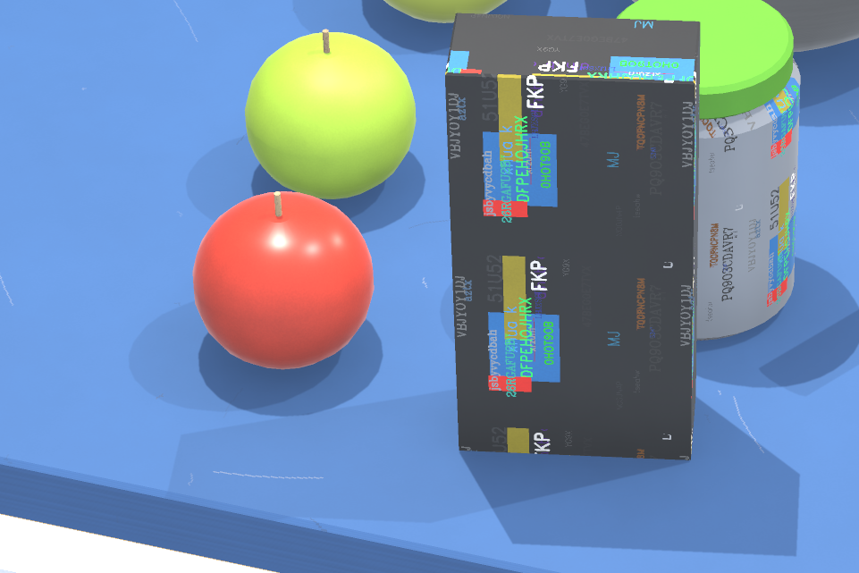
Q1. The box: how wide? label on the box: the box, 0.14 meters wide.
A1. 0.14 meters

